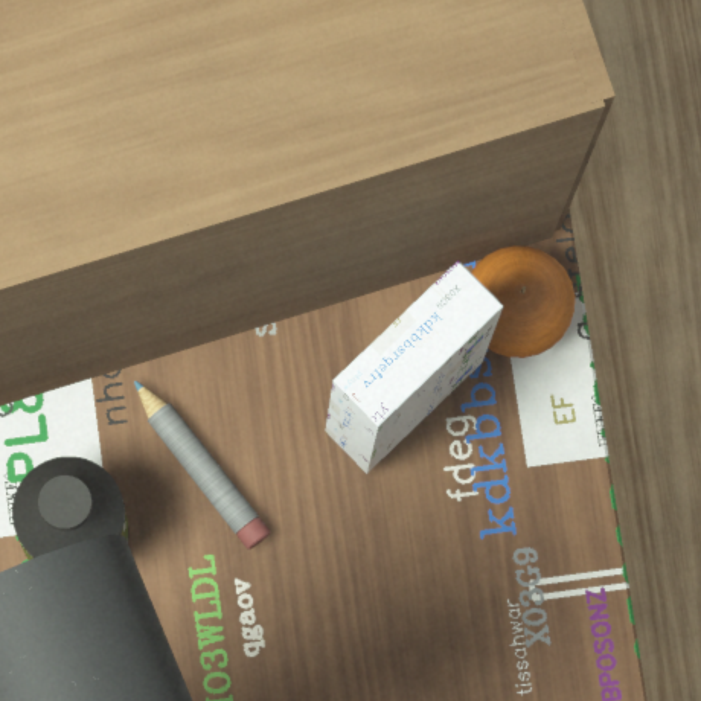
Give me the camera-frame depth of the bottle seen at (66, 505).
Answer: Roughly 2.06 m
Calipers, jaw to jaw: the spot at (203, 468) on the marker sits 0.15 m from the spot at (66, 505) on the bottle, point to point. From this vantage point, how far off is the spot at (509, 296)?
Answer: Roughly 2.25 m
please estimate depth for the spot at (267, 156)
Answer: Roughly 1.98 m
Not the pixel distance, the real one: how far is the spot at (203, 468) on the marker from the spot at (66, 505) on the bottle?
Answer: 0.15 m
